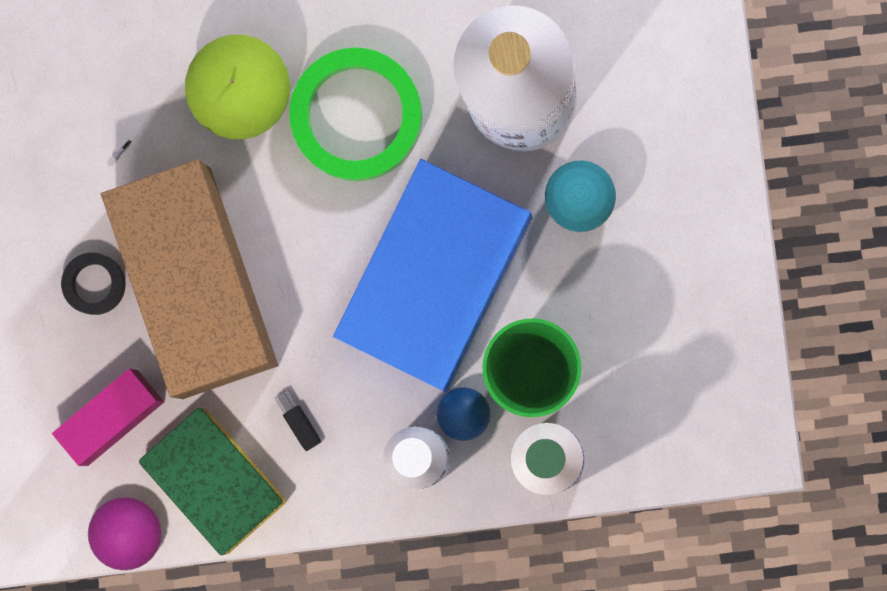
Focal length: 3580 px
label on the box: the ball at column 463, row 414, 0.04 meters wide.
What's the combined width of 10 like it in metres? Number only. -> 0.4
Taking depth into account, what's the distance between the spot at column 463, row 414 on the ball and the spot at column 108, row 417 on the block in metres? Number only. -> 0.27
